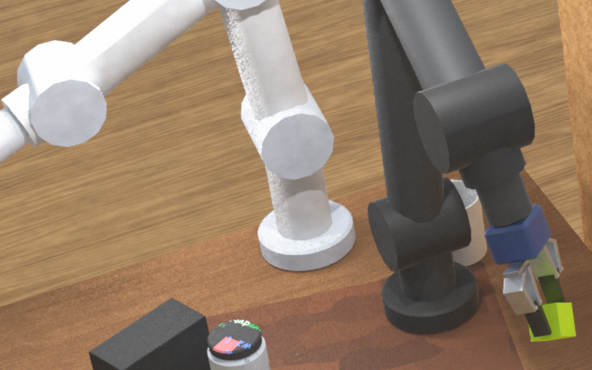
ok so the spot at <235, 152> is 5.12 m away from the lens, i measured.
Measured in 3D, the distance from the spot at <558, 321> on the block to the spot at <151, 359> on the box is 0.61 m.
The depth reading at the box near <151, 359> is 3.3 m.
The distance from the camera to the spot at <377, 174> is 4.98 m.
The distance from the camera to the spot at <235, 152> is 5.12 m.
